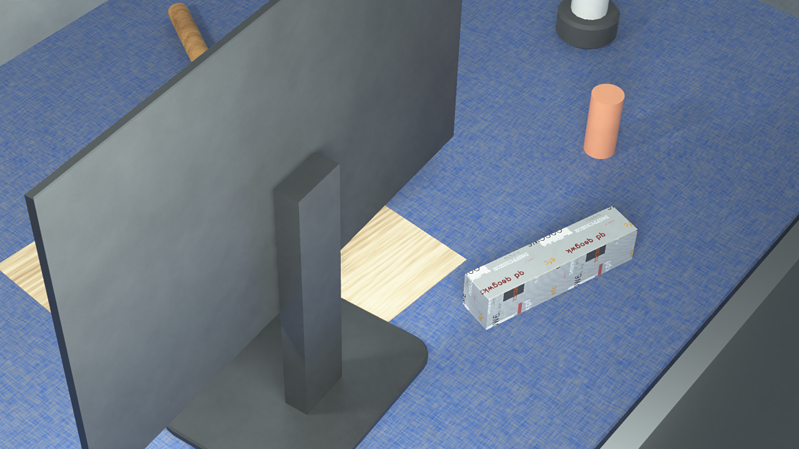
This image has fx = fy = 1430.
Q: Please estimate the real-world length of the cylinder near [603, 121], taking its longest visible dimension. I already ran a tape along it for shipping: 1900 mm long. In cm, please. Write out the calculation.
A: 1900 mm can't be right, so I'll go by the picture.
Depth ~ 155.8 cm
Opposite edges: (597, 158), (609, 84)
Apparent size = sqrt((609 - 597)**2 + (158 - 84)**2) = 75 px
True size = depth * apparent size / focal length = 155.8 * 75 / 1430 = 8.2 cm
